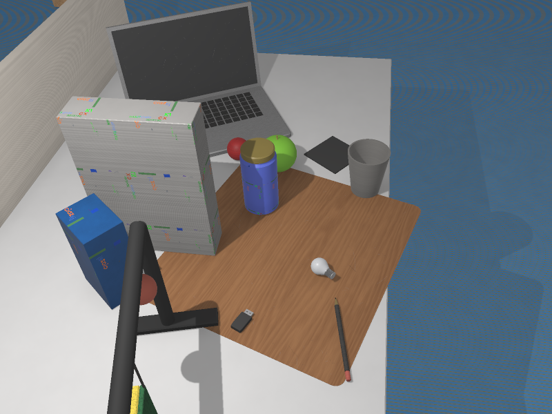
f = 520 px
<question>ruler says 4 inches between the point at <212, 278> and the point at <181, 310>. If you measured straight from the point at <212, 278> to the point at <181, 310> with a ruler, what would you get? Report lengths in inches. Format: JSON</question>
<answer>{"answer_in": 4}</answer>
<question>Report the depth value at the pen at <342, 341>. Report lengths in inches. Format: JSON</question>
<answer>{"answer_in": 40.7}</answer>
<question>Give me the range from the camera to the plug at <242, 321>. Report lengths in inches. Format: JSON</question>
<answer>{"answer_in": 42.4}</answer>
